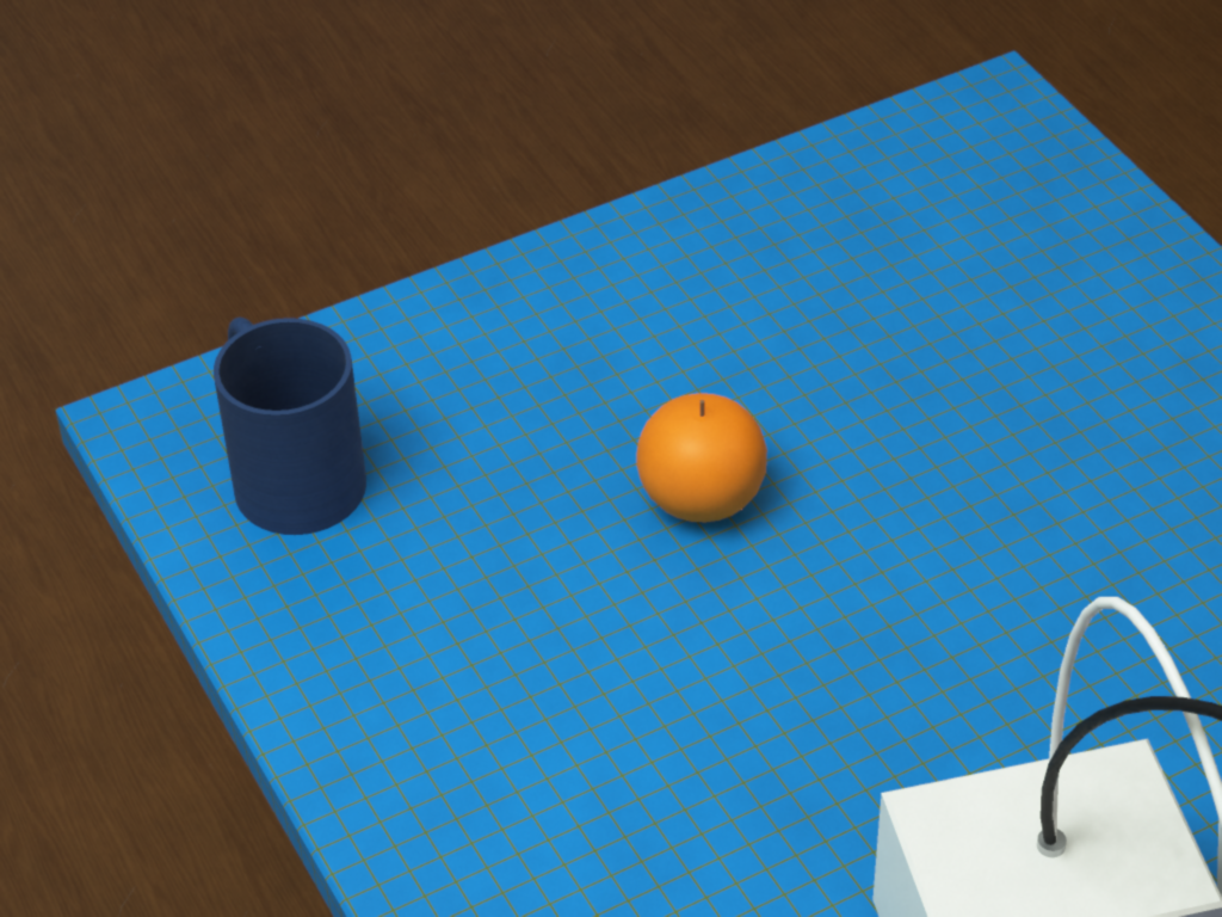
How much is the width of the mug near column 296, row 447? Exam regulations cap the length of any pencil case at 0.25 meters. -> The width of the mug near column 296, row 447 is 0.07 meters.
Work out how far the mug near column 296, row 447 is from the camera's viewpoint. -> Along the camera's viewing axis, the mug near column 296, row 447 is 1.44 meters out.
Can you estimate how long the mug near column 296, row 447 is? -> The true length of the mug near column 296, row 447, not its pixel size, is 0.12 meters.
